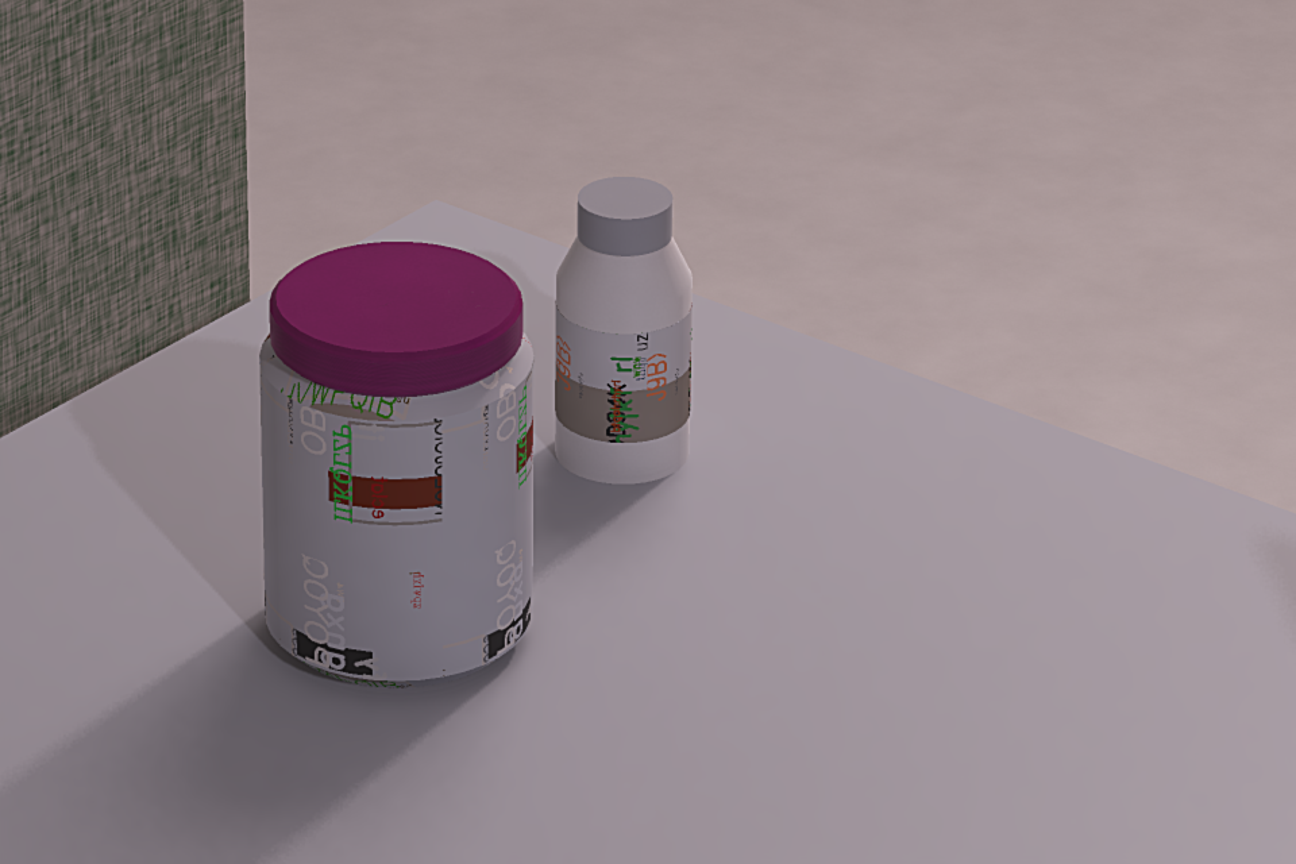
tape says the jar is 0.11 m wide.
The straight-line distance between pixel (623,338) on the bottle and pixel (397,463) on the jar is 0.21 m.
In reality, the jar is 0.11 m wide.
